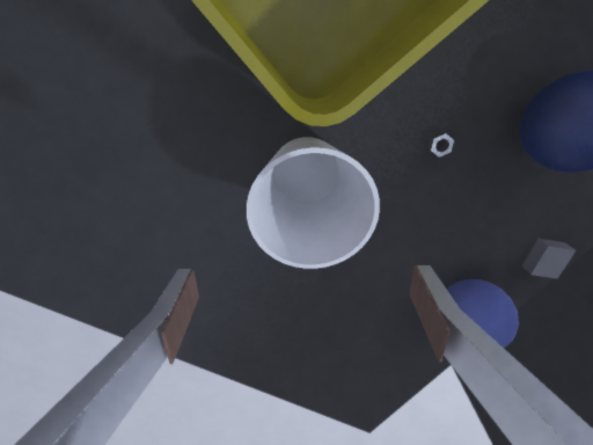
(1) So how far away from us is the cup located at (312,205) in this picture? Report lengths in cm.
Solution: About 28.5cm.
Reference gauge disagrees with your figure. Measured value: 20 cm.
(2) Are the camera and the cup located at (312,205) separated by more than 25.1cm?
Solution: No.
